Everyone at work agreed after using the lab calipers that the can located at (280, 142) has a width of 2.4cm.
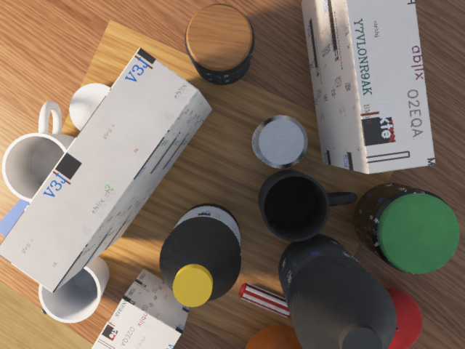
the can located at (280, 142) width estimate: 2.4cm
